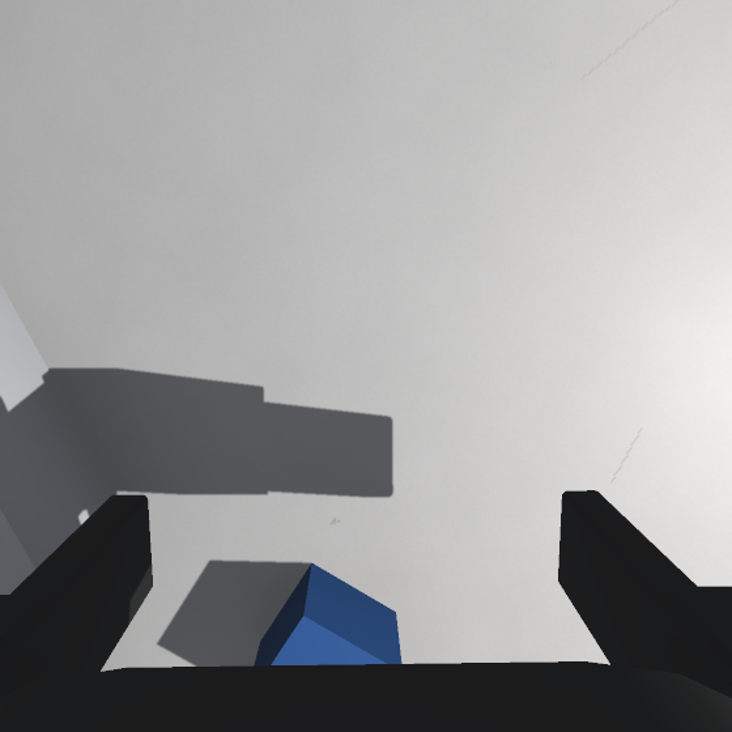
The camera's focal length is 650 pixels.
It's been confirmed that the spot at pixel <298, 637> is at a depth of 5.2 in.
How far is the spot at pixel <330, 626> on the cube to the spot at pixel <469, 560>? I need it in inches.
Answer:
Approximately 1.6 in.
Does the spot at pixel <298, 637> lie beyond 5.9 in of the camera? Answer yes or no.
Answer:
No.
